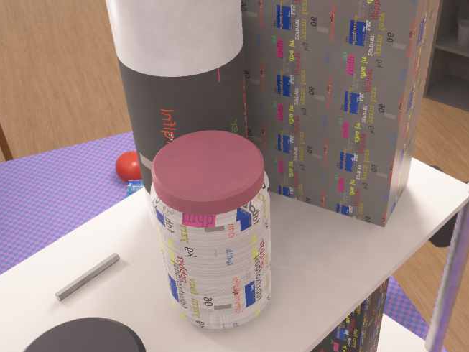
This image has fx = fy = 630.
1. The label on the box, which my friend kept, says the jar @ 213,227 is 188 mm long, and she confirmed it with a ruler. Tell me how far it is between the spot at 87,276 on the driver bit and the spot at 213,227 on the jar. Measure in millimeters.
213
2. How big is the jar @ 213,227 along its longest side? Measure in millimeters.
188
